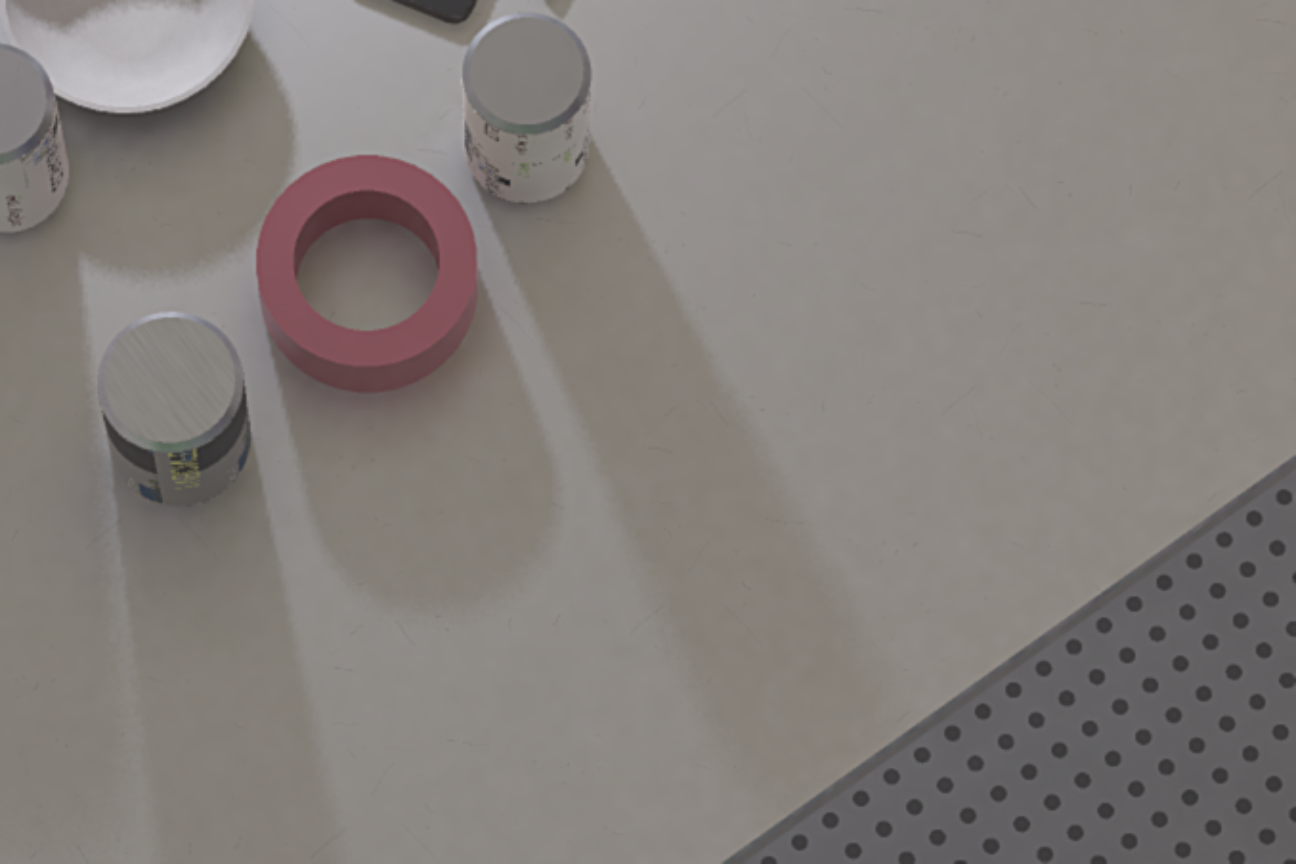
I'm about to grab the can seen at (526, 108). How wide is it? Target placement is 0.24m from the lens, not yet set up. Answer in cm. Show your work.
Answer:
Depth ≈ 345.3 cm
Opposite edges: (463, 108), (589, 108)
Size in the image = 589 − 463 = 126 px
Focal length ≈ 6780 px
Real size = depth × size in the image / focal length = 345.3 × 126 / 6780 = 6.4 cm
